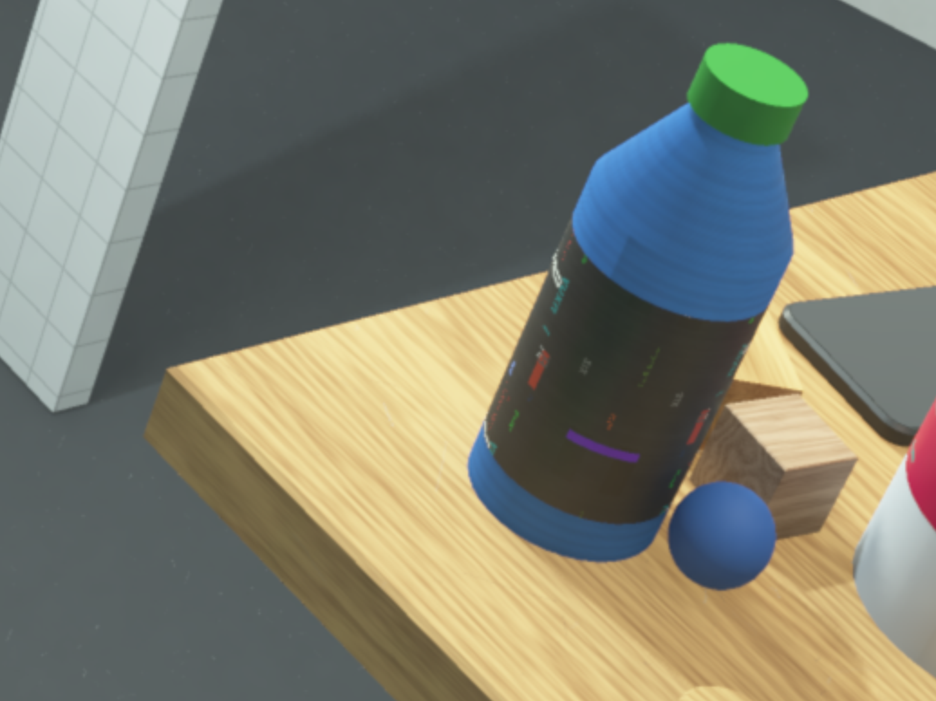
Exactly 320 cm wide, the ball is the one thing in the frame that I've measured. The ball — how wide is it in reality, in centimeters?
320 cm can't be right. It looks like about 3.1 cm.
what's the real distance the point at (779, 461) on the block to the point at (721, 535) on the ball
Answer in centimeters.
~4.1 cm
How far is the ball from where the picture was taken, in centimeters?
~78.2 cm
